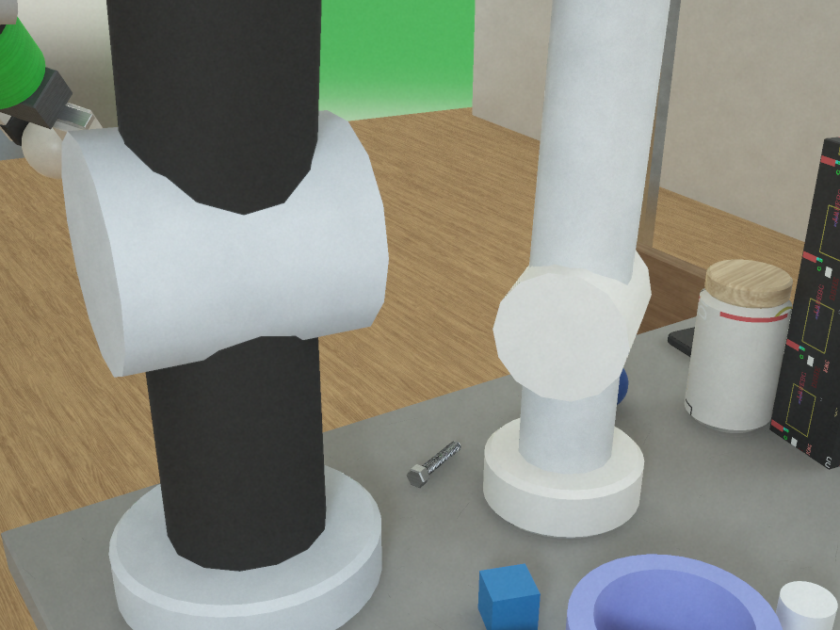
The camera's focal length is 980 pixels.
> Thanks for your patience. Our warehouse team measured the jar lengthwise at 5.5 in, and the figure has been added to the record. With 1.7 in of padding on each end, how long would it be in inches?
Going by the figure you gave, it's 8.9 in.
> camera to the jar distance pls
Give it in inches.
The camera is 30.1 in from the jar.
